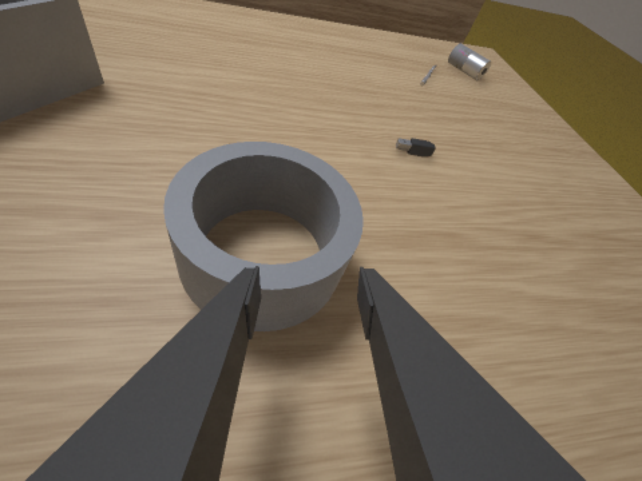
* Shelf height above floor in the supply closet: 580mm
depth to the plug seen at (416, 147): 298mm
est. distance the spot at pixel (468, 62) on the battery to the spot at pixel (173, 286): 462mm
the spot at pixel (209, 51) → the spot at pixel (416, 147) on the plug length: 246mm
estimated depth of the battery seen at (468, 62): 436mm
